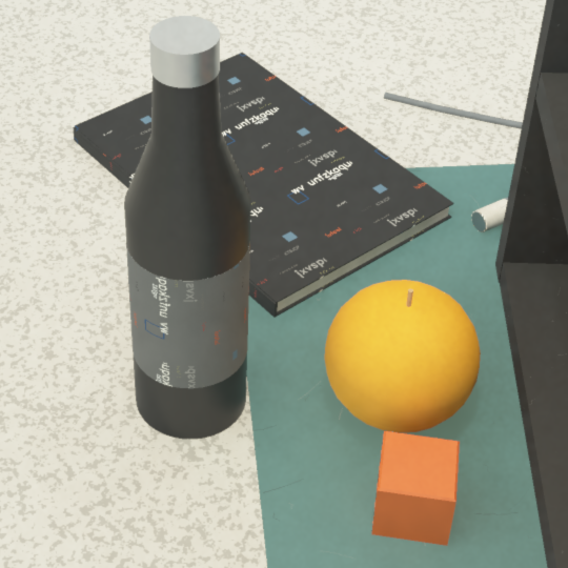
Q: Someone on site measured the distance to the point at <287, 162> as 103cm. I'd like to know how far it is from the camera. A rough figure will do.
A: 103cm
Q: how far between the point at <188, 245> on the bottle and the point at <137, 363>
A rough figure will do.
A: 12cm
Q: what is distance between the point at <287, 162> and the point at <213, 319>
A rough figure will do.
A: 28cm
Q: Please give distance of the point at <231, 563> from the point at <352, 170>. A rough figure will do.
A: 36cm
